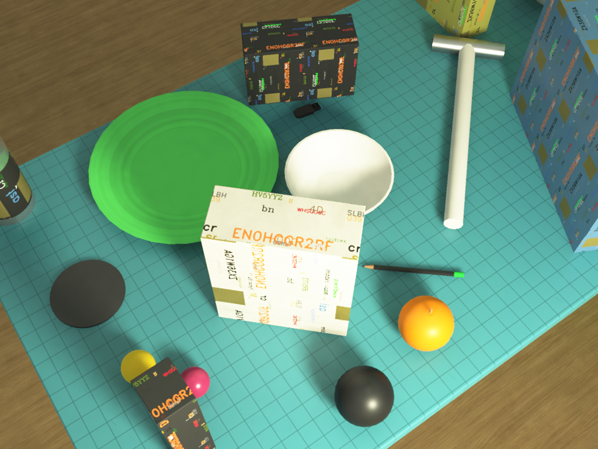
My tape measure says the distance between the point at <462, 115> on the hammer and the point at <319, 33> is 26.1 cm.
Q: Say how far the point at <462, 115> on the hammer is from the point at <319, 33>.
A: It comes to 26.1 cm.
